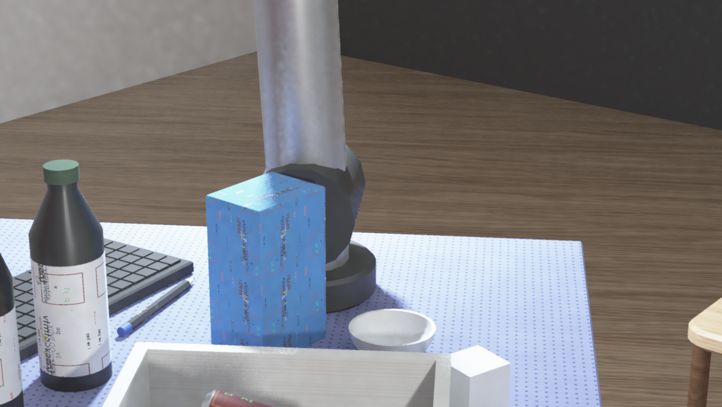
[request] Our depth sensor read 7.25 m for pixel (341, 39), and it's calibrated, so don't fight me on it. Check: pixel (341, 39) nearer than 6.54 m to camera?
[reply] no
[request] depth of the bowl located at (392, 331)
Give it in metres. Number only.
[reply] 1.78
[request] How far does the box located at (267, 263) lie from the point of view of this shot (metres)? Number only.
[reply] 1.68
